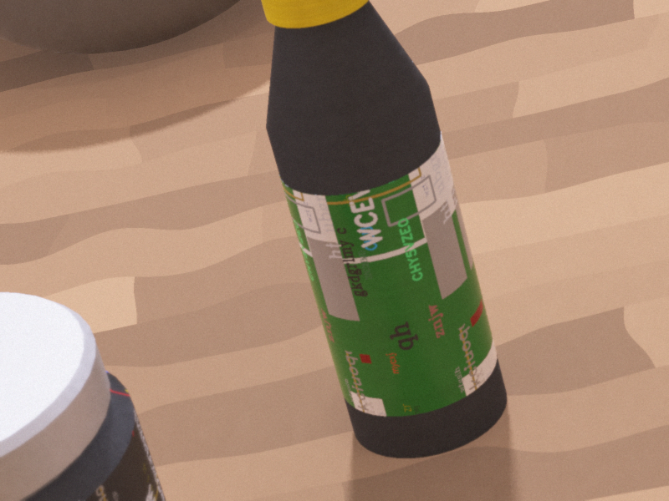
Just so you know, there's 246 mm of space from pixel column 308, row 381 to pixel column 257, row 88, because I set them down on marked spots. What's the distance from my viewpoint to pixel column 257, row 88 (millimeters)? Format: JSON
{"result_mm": 1085}

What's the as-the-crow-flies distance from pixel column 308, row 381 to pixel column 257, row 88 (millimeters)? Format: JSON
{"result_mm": 246}

